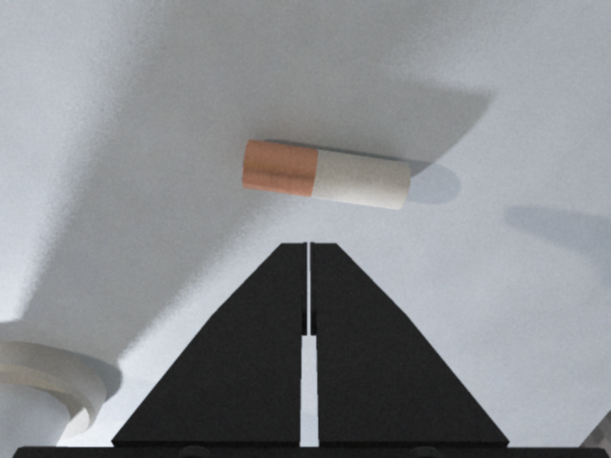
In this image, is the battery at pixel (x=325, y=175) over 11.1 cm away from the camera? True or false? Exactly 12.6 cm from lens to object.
true
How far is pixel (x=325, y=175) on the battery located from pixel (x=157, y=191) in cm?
6.9 cm
